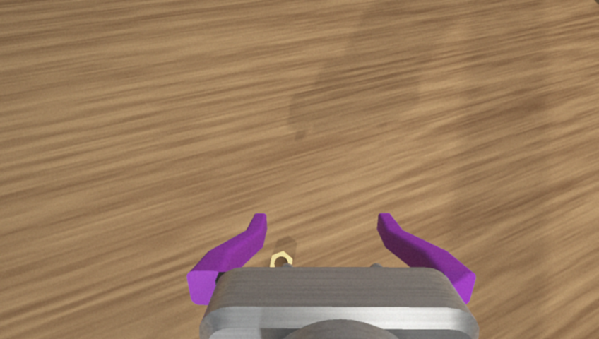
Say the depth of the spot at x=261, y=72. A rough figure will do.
28cm or so.
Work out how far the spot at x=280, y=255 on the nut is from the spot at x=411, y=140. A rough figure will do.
roughly 17cm
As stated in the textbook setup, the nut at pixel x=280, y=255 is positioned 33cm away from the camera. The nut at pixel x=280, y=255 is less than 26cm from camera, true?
No.
